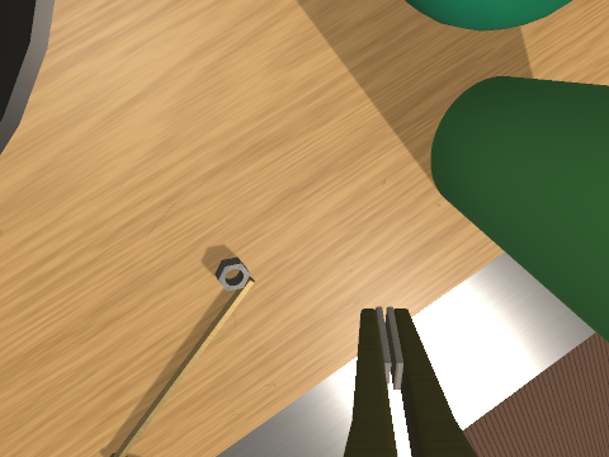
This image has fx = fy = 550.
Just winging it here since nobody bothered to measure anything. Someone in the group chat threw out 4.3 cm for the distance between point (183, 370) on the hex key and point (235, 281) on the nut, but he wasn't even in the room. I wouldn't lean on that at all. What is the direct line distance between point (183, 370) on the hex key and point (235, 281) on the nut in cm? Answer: Around 3.7 cm
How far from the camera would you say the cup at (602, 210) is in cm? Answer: Around 12.6 cm
